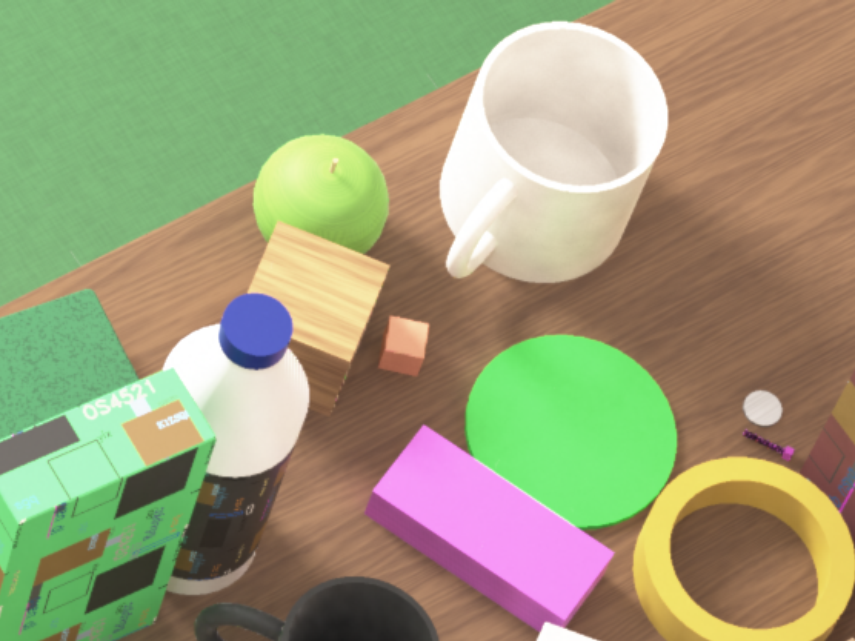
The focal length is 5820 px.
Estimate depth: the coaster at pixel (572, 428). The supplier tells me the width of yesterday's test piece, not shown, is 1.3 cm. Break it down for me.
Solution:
True size ≈ 9.8 cm
Endpoints: (488, 365), (664, 483)
Apparent size = √((664 − 488)² + (483 − 365)²) = 212 px
Depth = focal length × true size / apparent size = 5820 × 9.8 / 212 = 269.0 cm
